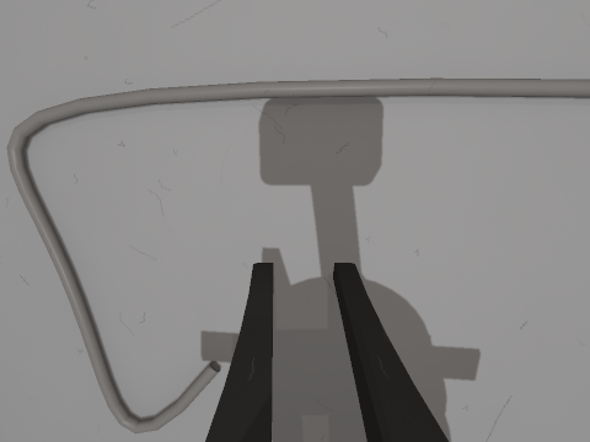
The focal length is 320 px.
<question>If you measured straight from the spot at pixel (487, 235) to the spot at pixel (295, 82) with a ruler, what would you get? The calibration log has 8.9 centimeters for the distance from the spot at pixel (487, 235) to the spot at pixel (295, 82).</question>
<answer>8.9 centimeters</answer>
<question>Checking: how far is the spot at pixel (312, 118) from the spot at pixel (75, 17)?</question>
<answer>9.8 centimeters</answer>
